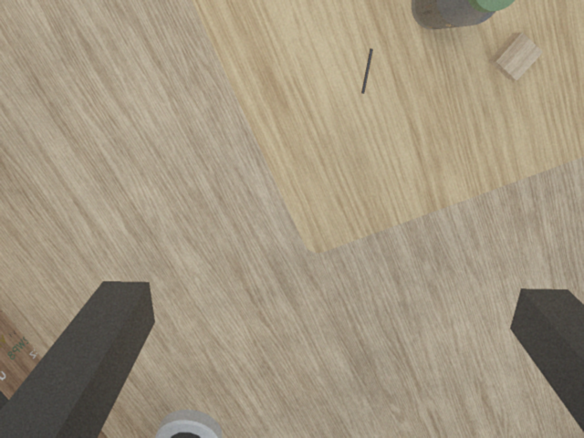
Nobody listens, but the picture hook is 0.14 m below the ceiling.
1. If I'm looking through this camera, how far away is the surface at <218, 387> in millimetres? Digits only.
561
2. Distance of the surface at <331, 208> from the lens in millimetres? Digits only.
457
